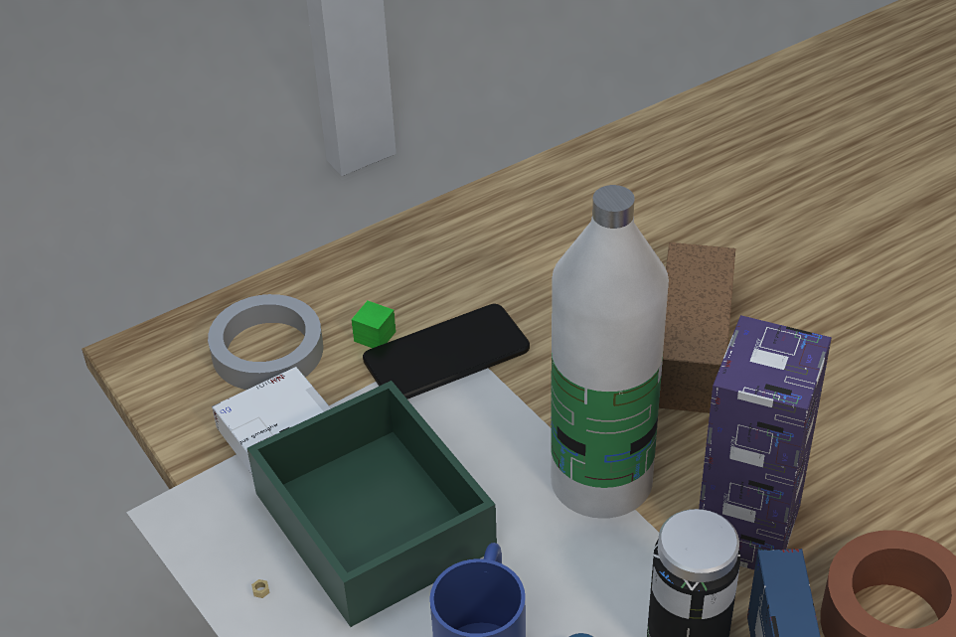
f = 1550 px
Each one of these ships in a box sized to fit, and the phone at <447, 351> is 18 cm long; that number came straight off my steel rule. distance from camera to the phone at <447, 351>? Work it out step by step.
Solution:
True span = 18.0 cm (from the question)
Opposite edges: (375, 379), (516, 326)
Apparent span = √((516 - 375)² + (379 - 326)²) = 151 px
Distance from the camera = focal length × true span / apparent span = 1550 × 18.0 / 151 = 184.8 cm
